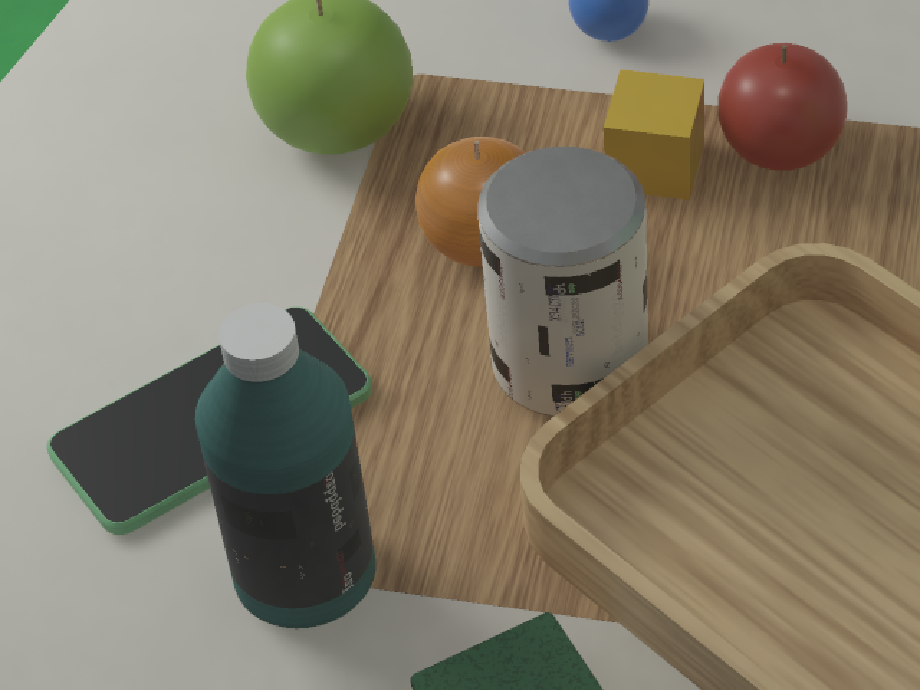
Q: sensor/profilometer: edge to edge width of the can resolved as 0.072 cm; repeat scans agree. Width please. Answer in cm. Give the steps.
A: 0.072 cm can't be right, so I'll go by the picture.
Distance ≈ 108.6 cm
Edges: (484, 287), (646, 273)
Size in the image = sqrt((646 - 484)^2 + (287 - 273)^2) = 163 px
Focal length ≈ 2440 px
Real size = distance * size in the image / focal length = 108.6 * 163 / 2440 = 7.3 cm
